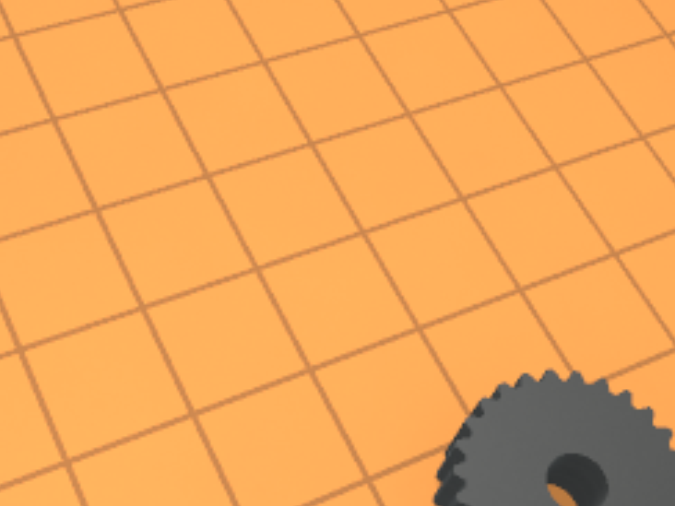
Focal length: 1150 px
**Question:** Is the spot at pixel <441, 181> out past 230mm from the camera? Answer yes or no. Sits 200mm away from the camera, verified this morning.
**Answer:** No

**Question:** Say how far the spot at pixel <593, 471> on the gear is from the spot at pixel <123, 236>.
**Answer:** 81mm

